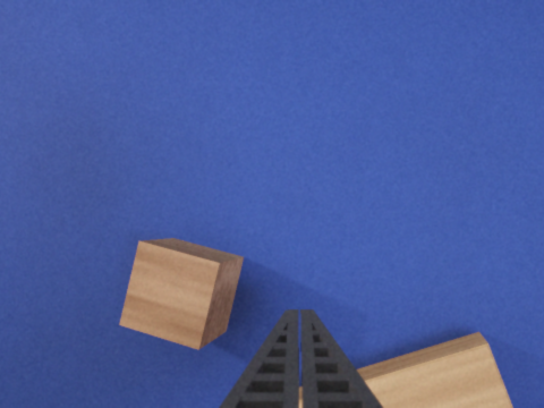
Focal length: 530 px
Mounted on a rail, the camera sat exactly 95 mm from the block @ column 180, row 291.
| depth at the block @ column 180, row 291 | 95 mm. |
